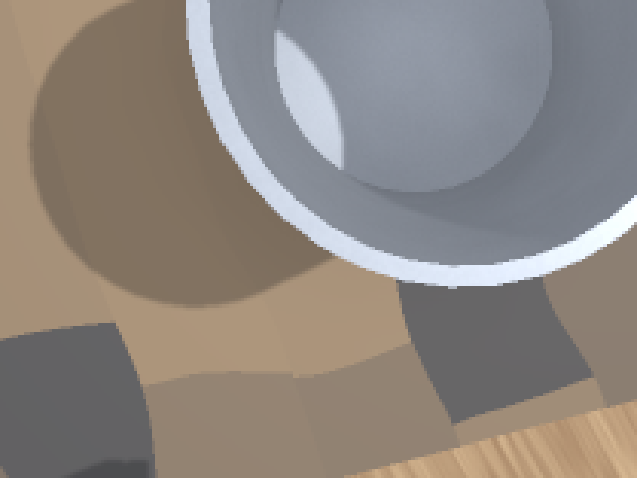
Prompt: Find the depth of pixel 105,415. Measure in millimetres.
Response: 241 millimetres

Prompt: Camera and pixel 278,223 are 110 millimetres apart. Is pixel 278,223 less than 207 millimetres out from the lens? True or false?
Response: True

